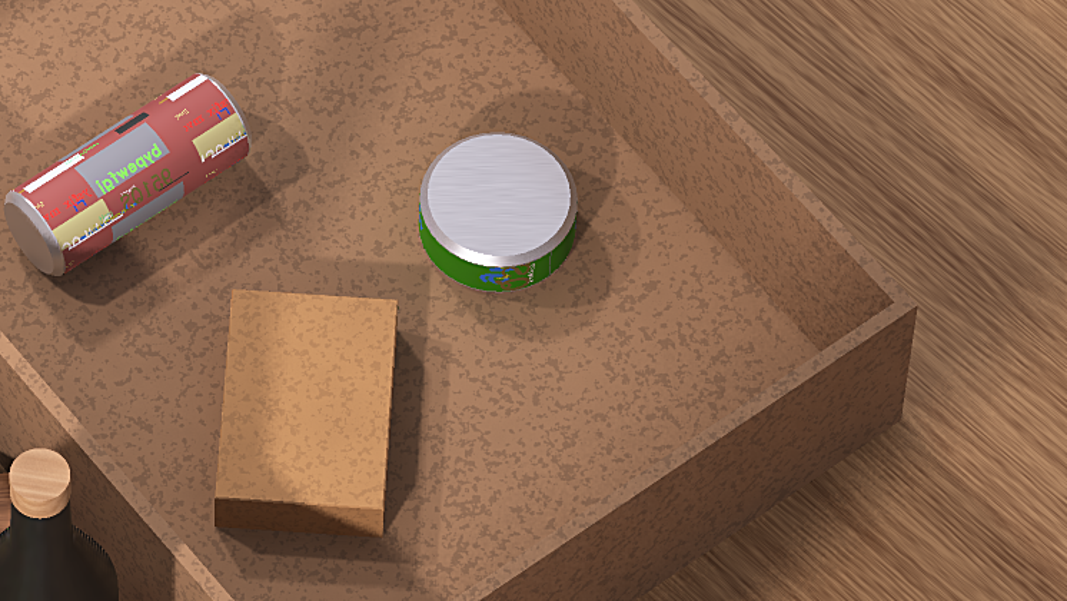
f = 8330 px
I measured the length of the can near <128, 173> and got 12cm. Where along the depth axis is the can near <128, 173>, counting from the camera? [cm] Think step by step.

Actual span ~ 12.0 cm (as stated)
Edges: (19, 244), (237, 104)
Apparent span = sqrt((237 - 19)**2 + (244 - 104)**2) = 259 px
Depth = focal length * actual span / apparent span = 8330 * 12.0 / 259 = 385.9 cm
